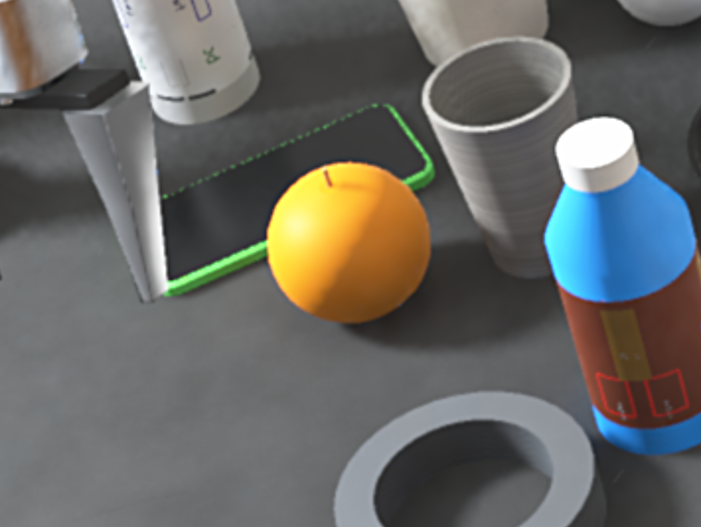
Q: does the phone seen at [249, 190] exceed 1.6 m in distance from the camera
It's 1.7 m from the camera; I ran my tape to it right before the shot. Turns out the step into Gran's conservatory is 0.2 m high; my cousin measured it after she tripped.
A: yes
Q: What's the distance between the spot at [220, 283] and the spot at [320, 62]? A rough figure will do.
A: It comes to 0.2 m.
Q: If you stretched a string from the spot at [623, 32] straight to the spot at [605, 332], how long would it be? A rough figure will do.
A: Straight line: 0.4 m.
